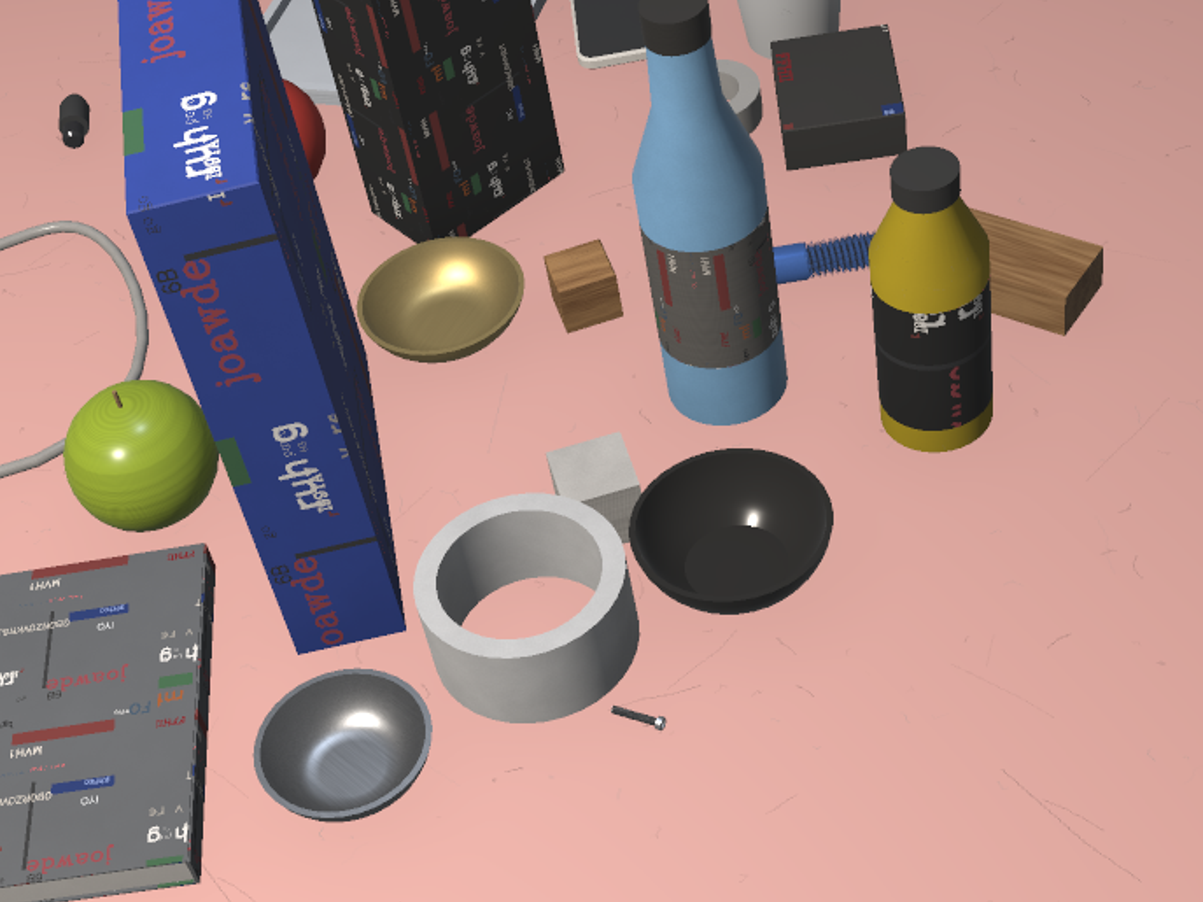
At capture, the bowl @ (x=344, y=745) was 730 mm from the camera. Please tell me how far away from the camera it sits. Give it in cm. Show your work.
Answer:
Distance from the camera = 73.0 cm (from the question)
Answer: 73.0 cm
